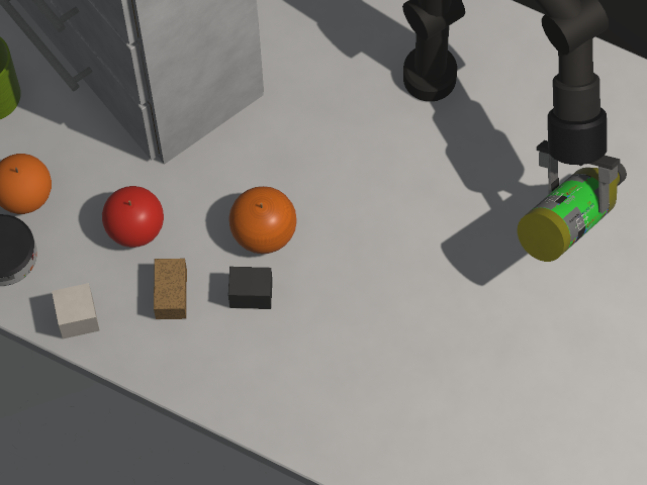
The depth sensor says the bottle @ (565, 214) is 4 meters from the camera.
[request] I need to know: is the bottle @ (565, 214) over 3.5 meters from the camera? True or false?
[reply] true
